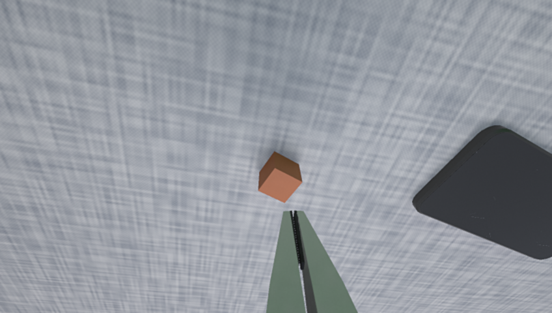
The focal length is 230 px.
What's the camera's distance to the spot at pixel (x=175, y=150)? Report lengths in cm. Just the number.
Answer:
14.7
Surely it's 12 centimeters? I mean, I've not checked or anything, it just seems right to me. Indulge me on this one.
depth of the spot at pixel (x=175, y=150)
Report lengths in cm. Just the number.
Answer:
14.7
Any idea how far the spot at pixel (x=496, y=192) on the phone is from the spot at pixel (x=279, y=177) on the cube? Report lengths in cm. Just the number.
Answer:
15.3
